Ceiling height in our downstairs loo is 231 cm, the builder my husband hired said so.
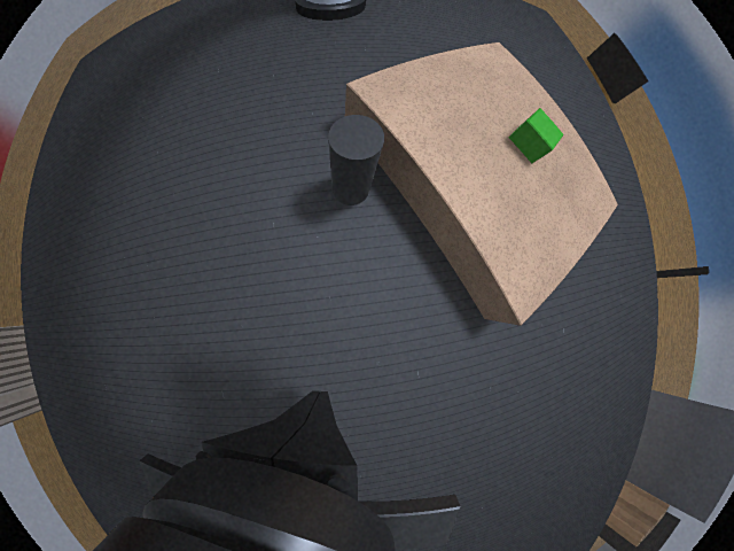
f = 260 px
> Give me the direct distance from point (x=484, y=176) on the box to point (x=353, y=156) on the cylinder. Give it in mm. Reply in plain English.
I get 91mm.
